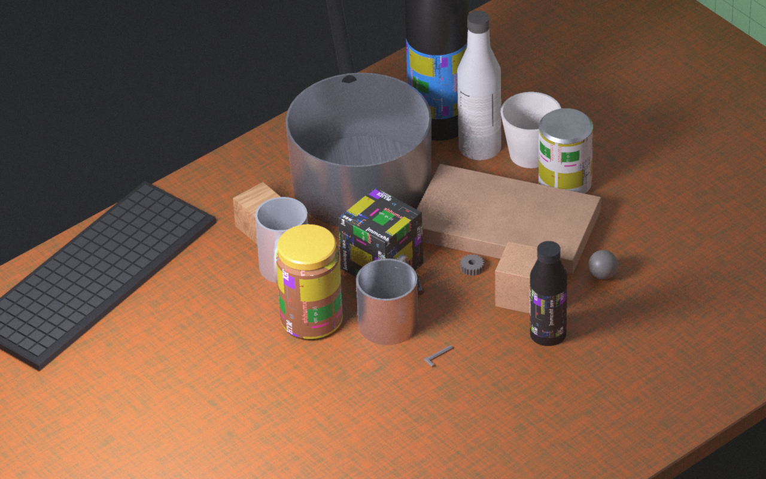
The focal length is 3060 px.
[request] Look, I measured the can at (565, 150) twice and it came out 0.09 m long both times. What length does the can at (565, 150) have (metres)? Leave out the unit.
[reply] 0.09
